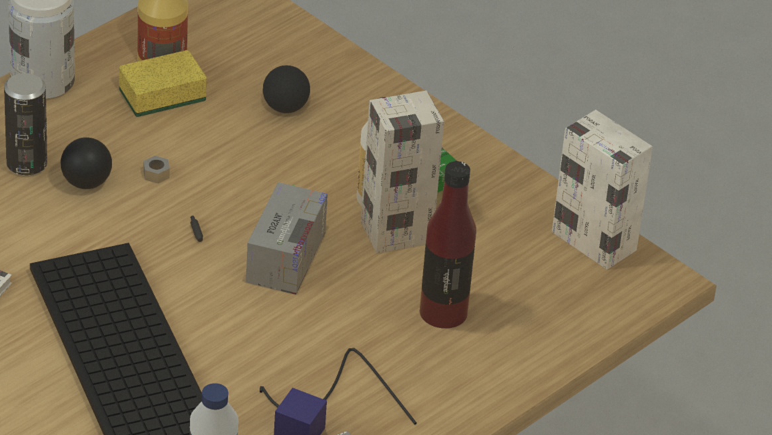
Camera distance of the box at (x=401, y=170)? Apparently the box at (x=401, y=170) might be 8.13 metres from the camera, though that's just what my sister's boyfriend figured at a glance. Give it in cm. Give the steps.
True span ≈ 9.5 cm
Opposite edges: (364, 168), (438, 174)
Span in pixels = √((438 - 364)² + (174 - 168)²) = 74 px
Focal length ≈ 2980 px
Depth = focal length · true span / span in pixels = 2980 · 9.5 / 74 = 382.6 cm
